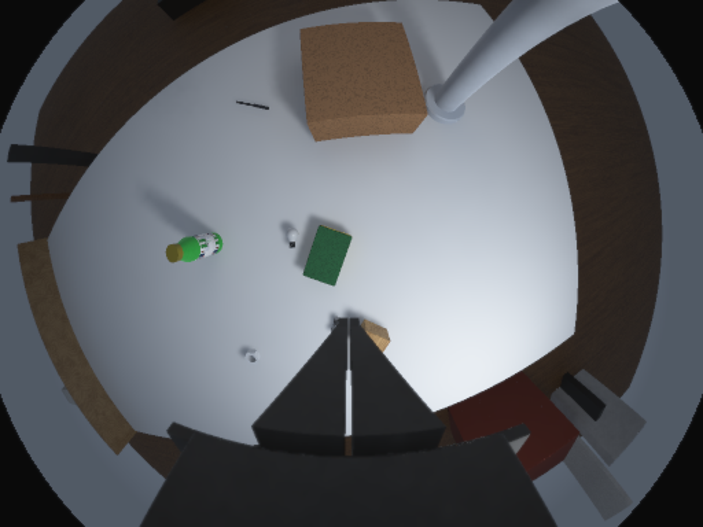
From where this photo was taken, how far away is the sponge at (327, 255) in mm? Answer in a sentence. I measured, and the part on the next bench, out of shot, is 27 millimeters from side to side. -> The z-distance from the camera to the sponge at (327, 255) is 411 millimeters.
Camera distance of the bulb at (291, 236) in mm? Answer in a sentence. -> Along the camera's viewing axis, the bulb at (291, 236) is 406 millimeters out.
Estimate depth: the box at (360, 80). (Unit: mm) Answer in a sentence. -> The box at (360, 80) sits 286 millimeters from the camera.
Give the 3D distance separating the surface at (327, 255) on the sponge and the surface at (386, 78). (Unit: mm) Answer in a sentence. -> Measured in 3D, the distance from the surface at (327, 255) on the sponge to the surface at (386, 78) is 321 millimeters.
